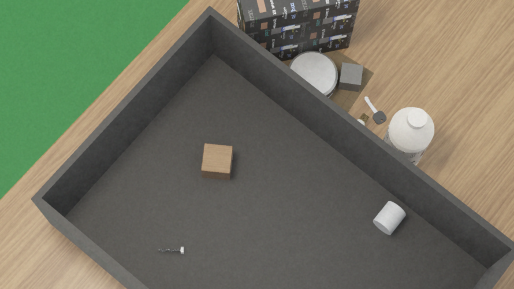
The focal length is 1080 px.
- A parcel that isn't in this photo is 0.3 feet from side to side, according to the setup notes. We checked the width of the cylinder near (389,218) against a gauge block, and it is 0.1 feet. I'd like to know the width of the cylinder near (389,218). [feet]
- 0.1 feet.
